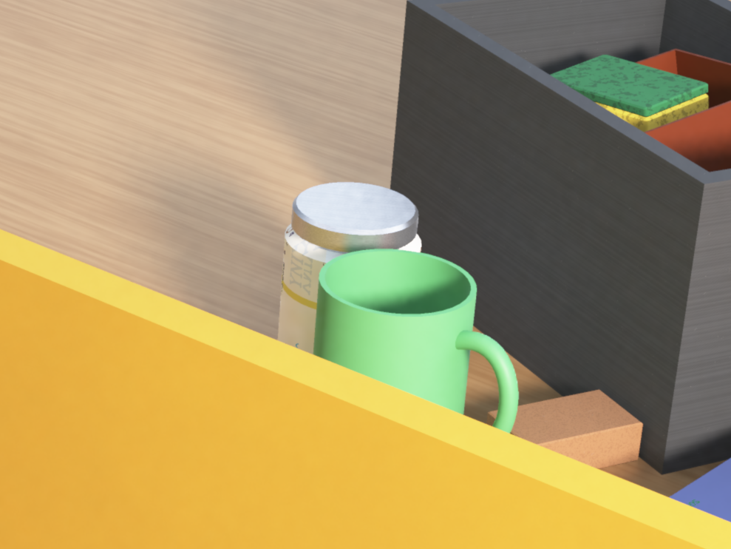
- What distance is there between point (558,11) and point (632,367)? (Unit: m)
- roughly 0.29 m
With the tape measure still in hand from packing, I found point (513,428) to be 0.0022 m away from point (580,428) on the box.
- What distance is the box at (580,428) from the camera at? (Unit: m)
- roughly 1.29 m
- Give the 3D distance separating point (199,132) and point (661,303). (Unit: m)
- roughly 0.52 m
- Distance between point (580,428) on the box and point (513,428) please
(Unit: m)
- About 0.04 m, going by the photo. Is 0.0022 m a typo?
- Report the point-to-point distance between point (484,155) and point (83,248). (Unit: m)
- roughly 0.27 m
